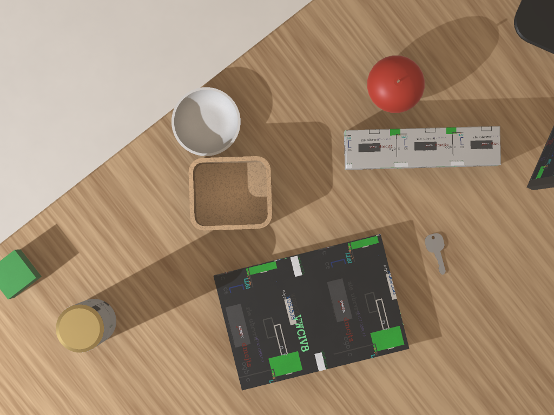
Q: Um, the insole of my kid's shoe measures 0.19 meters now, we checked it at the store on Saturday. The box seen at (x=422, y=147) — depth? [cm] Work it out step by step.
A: Real size ≈ 18.1 cm
Edges: (344, 150), (500, 145)
Size in pixels = √((500 - 344)² + (150 - 145)²) = 156 px
Focal length ≈ 1480 px
Distance = focal length · real size / size in pixels = 1480 · 18.1 / 156 = 171.7 cm
